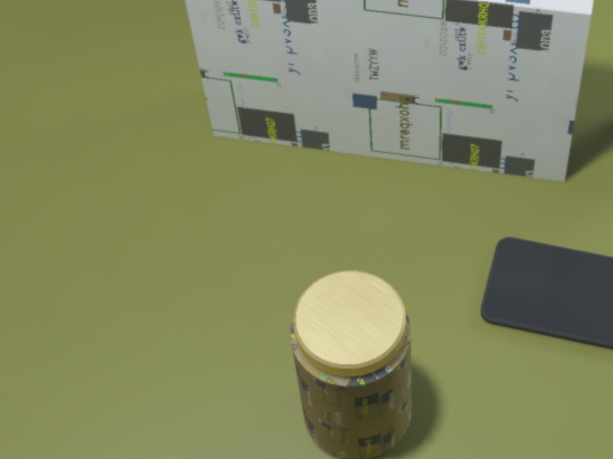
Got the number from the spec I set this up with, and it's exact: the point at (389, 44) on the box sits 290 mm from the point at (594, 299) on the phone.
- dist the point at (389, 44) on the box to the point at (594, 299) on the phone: 290 mm
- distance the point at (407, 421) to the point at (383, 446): 32 mm
